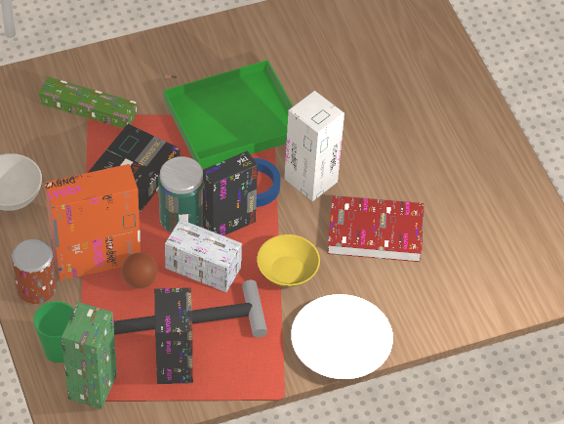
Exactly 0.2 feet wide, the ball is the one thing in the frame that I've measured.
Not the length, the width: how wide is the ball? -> 0.2 feet
